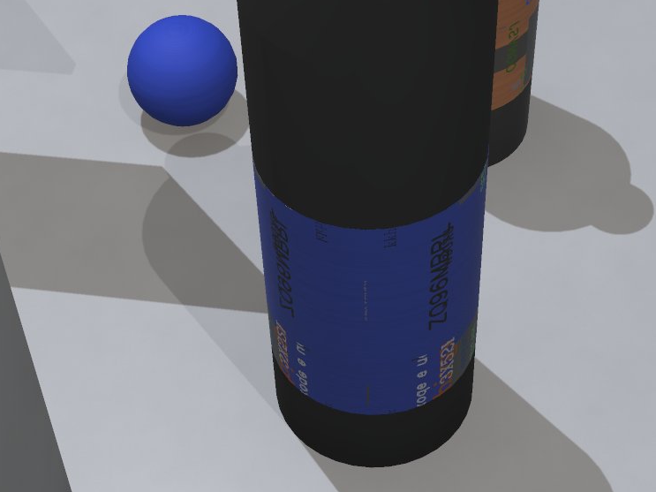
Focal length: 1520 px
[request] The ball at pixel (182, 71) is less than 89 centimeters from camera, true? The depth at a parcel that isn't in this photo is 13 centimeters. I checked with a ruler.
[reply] yes
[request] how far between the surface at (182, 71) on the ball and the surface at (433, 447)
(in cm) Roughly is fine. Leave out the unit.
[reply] 23
